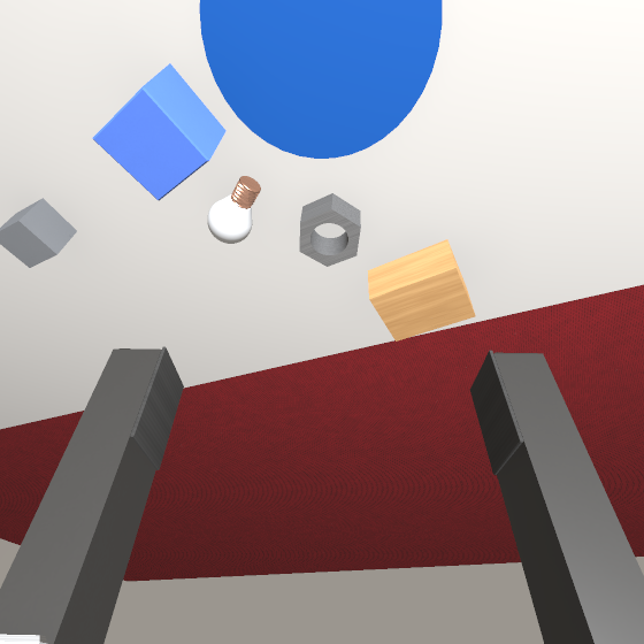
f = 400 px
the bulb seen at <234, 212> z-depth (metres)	0.204
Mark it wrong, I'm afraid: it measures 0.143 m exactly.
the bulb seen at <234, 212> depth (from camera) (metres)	0.143
